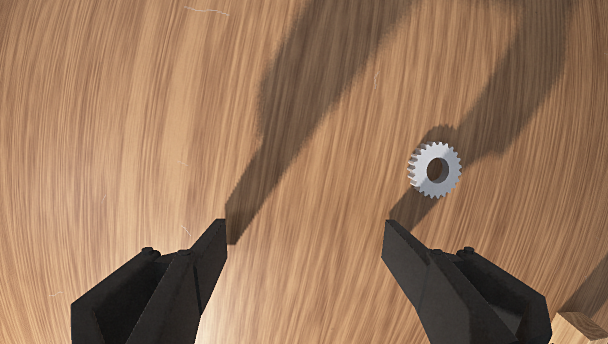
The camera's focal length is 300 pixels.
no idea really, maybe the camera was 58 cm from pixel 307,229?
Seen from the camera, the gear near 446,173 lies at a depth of 14.7 cm.
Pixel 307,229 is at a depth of 15.5 cm.
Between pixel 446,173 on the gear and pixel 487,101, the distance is 5.1 cm.
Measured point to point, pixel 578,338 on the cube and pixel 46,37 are 44.2 cm apart.
